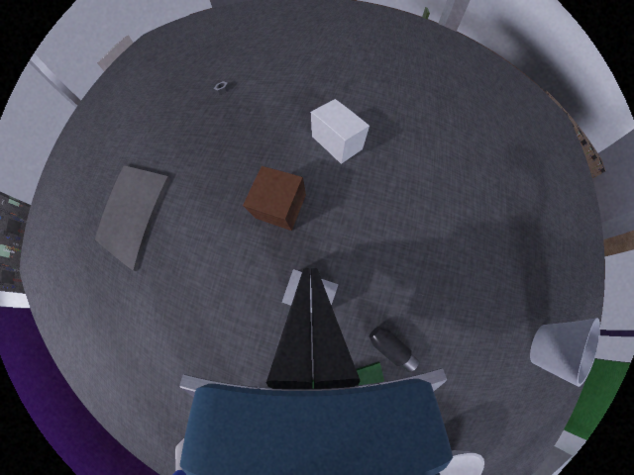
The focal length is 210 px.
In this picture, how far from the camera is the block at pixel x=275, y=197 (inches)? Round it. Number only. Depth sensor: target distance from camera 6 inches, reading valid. 6
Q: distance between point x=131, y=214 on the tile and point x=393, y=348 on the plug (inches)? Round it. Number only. 12
